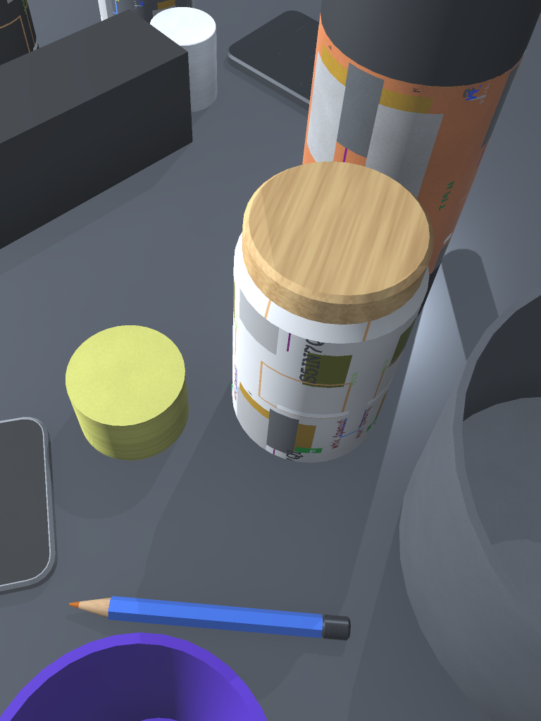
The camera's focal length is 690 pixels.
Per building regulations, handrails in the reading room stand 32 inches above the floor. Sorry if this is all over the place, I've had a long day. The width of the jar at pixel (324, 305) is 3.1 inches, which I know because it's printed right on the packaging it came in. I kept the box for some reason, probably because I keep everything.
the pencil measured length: 5.3 inches
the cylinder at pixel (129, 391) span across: 2.3 inches
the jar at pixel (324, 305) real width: 3.1 inches
